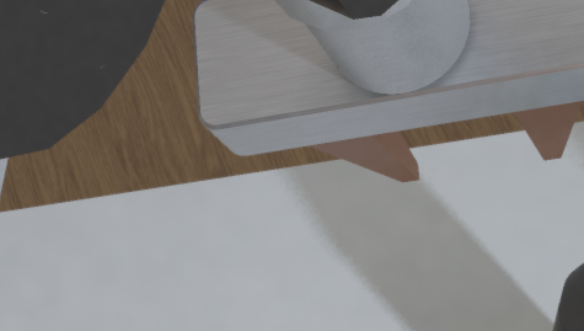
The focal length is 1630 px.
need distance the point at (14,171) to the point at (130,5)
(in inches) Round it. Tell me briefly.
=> The straight-line distance between the point at (14,171) and the point at (130,5) is 79 in.
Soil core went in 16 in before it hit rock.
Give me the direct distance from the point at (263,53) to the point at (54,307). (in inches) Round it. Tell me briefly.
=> Straight-line distance, the point at (263,53) to the point at (54,307): 13 in.
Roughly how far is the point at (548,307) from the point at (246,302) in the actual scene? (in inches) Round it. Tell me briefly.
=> The Euclidean distance from the point at (548,307) to the point at (246,302) measures 6 in.
